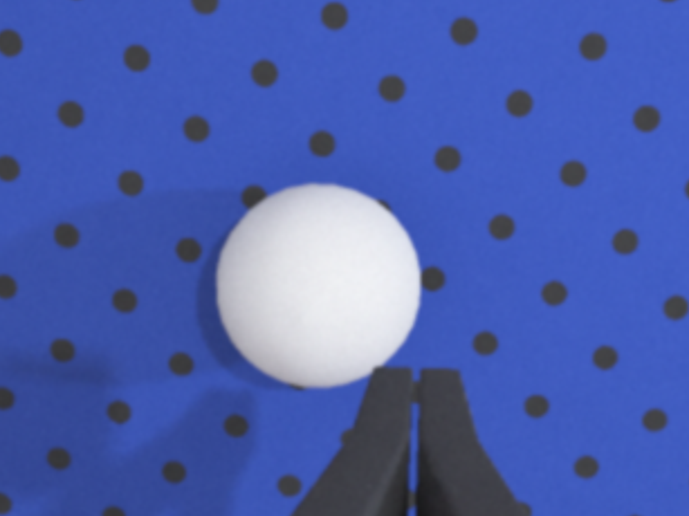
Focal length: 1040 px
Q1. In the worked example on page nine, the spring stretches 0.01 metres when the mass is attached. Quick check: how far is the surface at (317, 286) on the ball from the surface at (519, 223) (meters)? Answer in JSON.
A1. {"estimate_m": 0.078}

